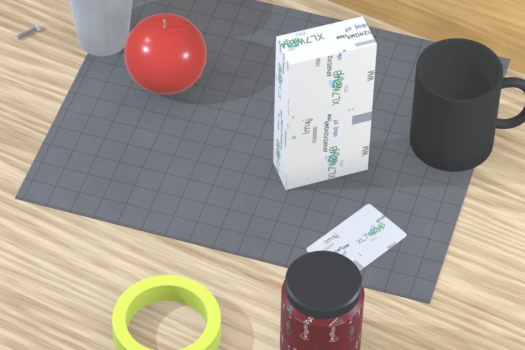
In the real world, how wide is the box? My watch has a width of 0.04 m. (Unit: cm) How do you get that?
Depth ≈ 210.5 cm
Edges: (274, 101), (372, 104)
Span in pixels = √((372 - 274)² + (104 - 101)²) = 98 px
Focal length ≈ 2200 px
Real span = depth × span in pixels / focal length = 210.5 × 98 / 2200 = 9.4 cm
